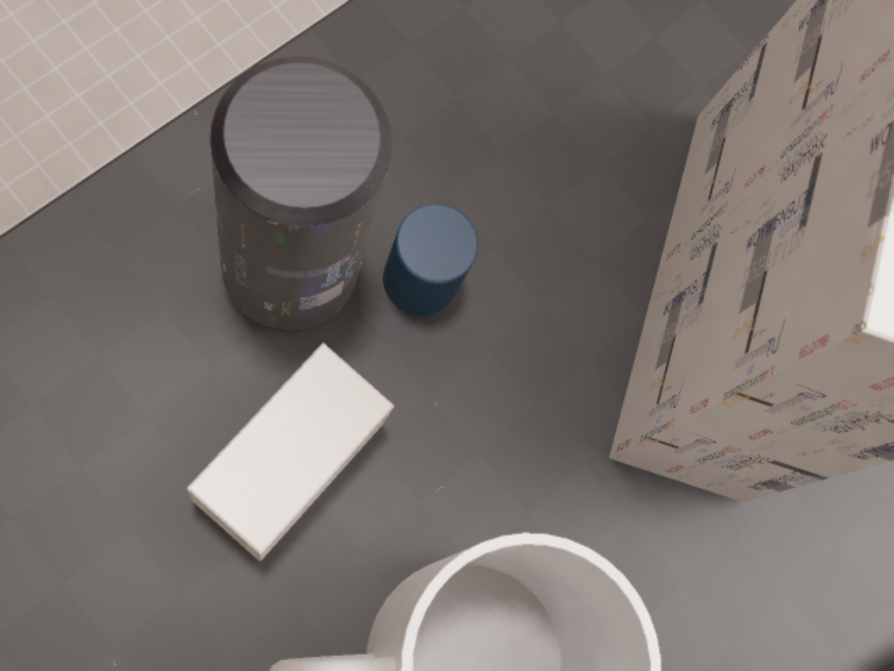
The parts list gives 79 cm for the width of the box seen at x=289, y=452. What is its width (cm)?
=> Roughly 3.5 cm. The 79 cm figure must have the wrong number or unit.
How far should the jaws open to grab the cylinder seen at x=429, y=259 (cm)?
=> 2.8 cm.
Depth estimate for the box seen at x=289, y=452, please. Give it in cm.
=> 42.4 cm.
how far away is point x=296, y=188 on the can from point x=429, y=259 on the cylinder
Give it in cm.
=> 10 cm.
